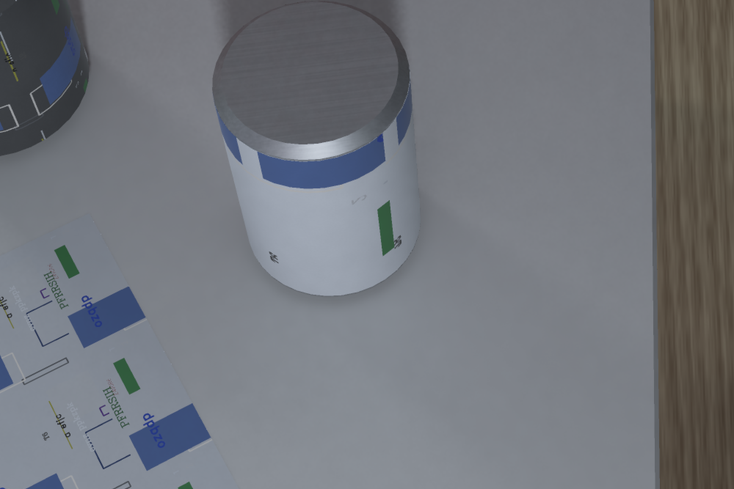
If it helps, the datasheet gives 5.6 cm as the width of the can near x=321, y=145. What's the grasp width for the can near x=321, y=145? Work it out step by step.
Physical size: about 5.6 cm (as stated)
So the width is 5.6 cm.
